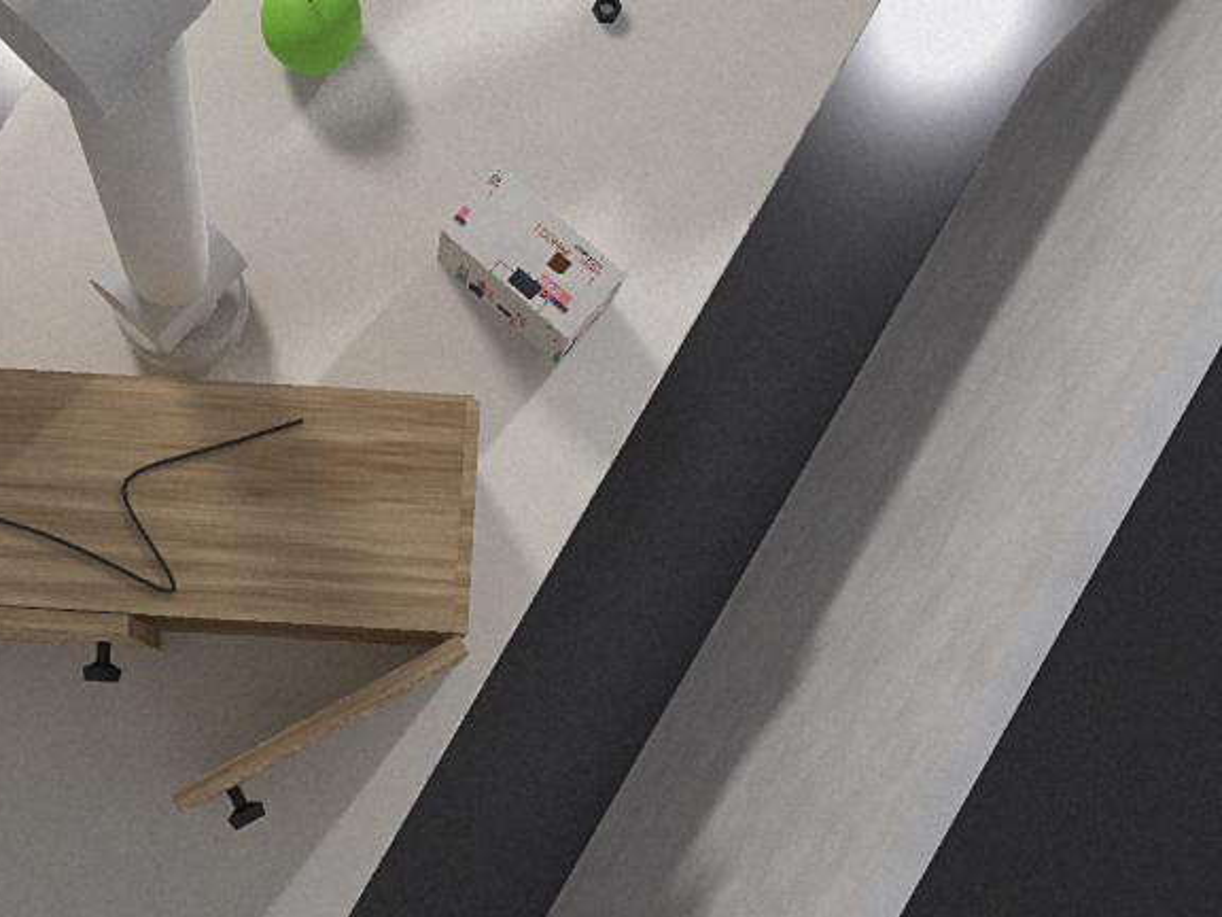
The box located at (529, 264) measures 0.09 m across.
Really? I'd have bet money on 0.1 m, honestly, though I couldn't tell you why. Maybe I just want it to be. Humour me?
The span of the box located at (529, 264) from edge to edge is 0.09 m.
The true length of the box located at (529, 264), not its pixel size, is 0.12 m.
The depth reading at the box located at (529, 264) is 1.27 m.
